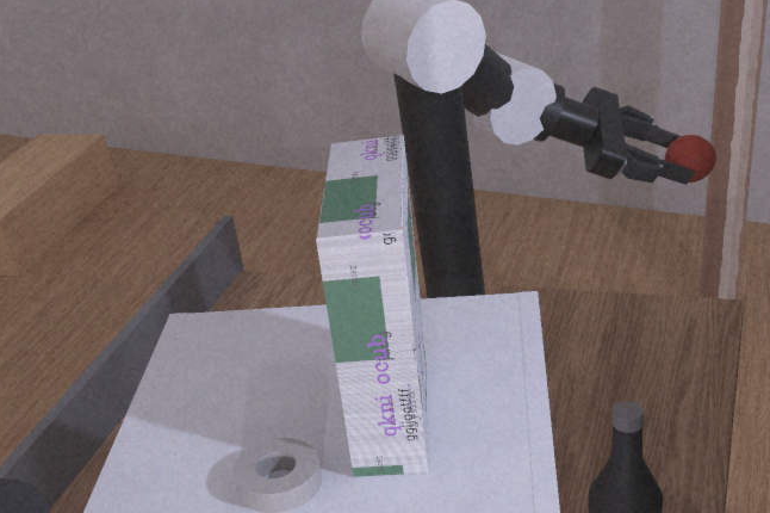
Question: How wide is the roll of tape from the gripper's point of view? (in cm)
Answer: Around 6 cm across.

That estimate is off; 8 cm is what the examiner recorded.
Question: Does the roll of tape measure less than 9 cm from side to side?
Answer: yes

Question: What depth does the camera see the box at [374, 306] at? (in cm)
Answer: That's 88 cm.

